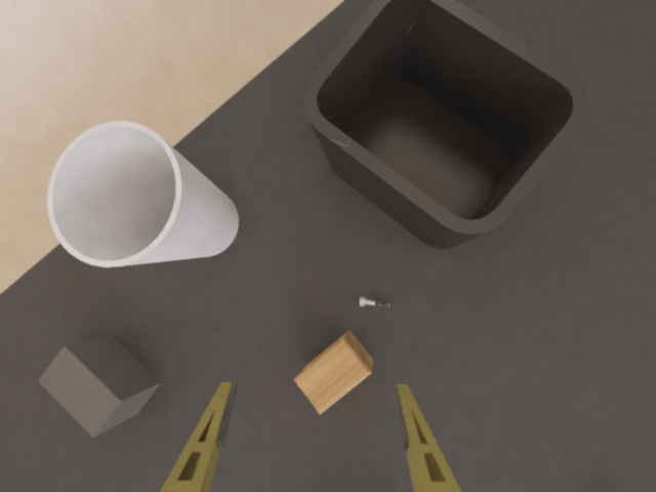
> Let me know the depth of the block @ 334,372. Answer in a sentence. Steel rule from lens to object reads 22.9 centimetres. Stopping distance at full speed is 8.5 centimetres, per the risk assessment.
The stated value is 22.9 centimetres.
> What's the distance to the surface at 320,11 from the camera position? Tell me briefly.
74.5 centimetres.
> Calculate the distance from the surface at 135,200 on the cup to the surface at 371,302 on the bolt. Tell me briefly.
Straight line: 18 centimetres.
